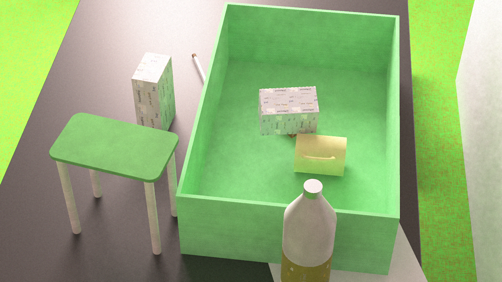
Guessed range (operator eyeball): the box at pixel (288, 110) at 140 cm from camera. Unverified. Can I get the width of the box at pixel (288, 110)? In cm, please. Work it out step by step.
Depth ≈ 167.0 cm
Edge pixels: (258, 112), (318, 109)
Apparent span = √((318 − 258)² + (112 − 109)²) = 60 px
Focal length ≈ 820 px
Real span = depth × apparent span / focal length = 167.0 × 60 / 820 = 12.2 cm
